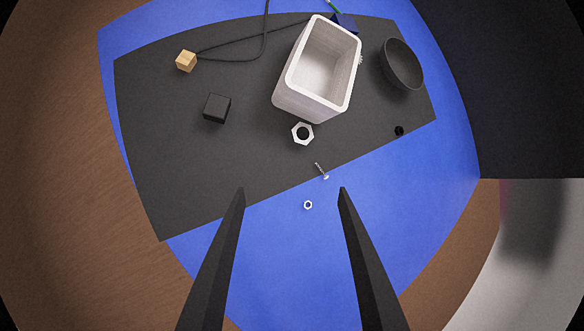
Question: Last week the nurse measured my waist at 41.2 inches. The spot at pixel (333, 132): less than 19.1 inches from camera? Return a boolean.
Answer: True

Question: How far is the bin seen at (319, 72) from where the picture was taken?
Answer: Approx. 12.5 inches

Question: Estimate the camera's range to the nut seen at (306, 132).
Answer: Approx. 11.8 inches

